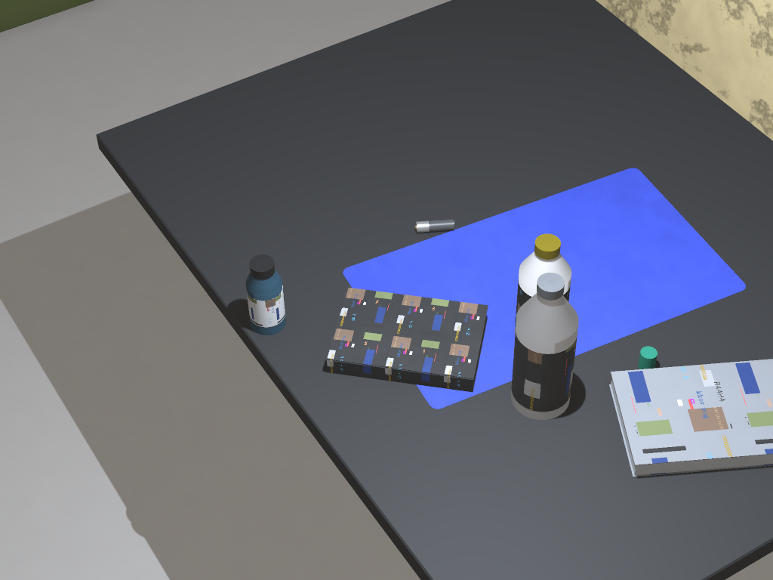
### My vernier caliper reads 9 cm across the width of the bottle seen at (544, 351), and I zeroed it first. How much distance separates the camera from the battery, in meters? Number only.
2.57

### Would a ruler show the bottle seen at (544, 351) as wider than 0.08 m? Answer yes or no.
Yes

